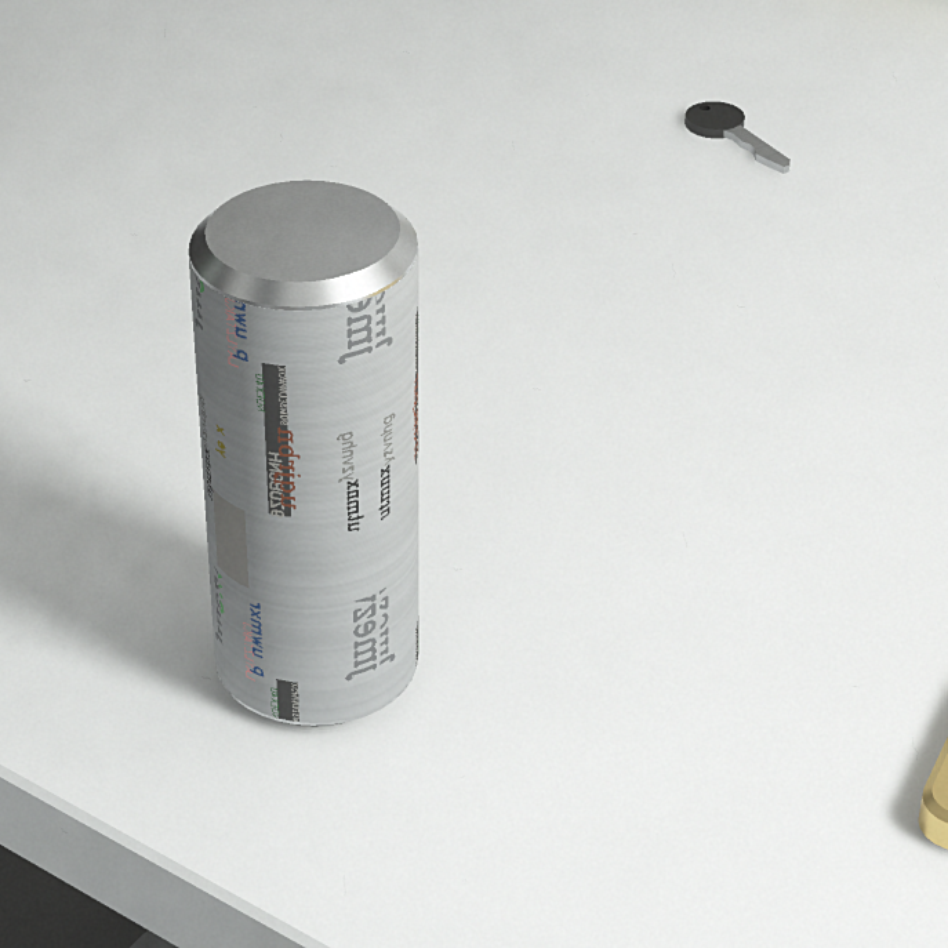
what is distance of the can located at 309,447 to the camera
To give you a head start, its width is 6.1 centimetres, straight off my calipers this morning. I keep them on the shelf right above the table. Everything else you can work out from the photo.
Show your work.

Actual span ≈ 6.1 cm (as stated)
Edges: (202, 453), (417, 453)
Span in pixels = 417 − 202 = 215 px
Focal length ≈ 2410 px
Distance = focal length × actual span / span in pixels = 2410 × 6.1 / 215 = 68.4 cm
